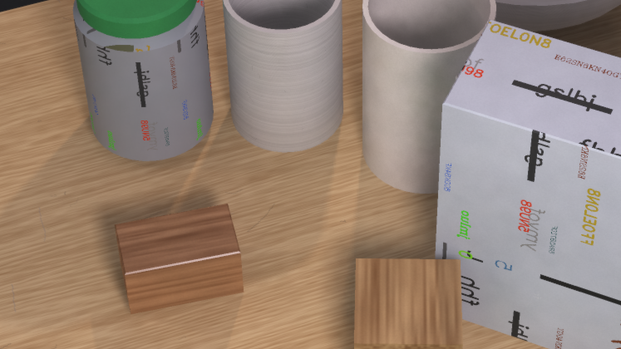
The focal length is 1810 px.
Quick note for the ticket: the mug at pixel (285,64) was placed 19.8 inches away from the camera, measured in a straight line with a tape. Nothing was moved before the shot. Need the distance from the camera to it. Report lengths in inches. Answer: 19.8
